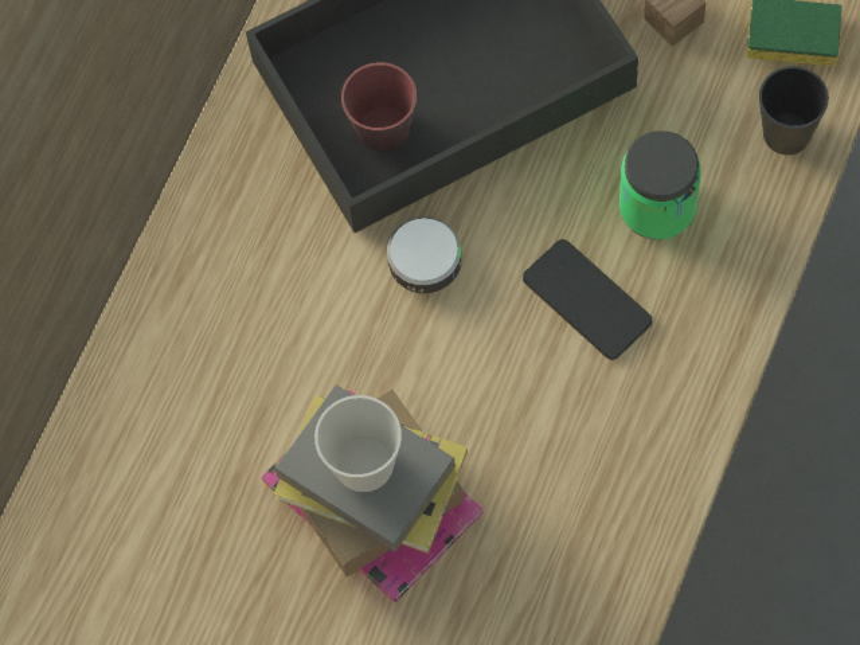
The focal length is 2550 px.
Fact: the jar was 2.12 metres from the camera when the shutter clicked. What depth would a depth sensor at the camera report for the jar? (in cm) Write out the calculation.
Distance from the camera ≈ 212.0 cm (given)
So the depth is 212.0 cm.
